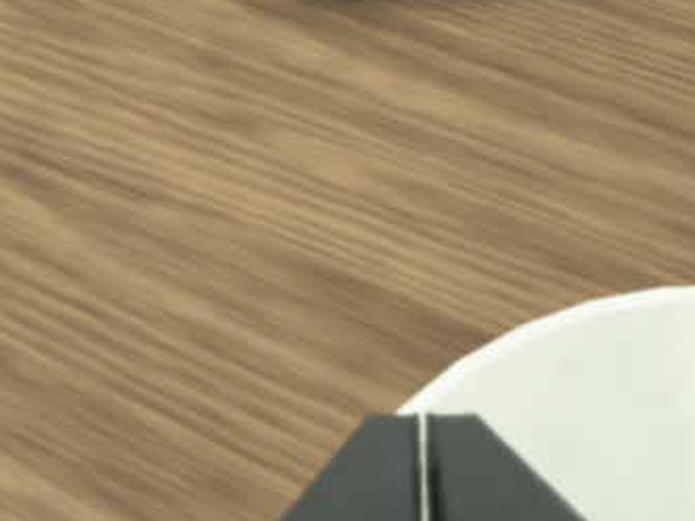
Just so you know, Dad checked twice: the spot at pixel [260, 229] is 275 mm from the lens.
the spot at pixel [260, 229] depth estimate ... 275 mm
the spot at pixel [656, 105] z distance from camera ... 298 mm
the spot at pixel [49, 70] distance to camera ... 319 mm
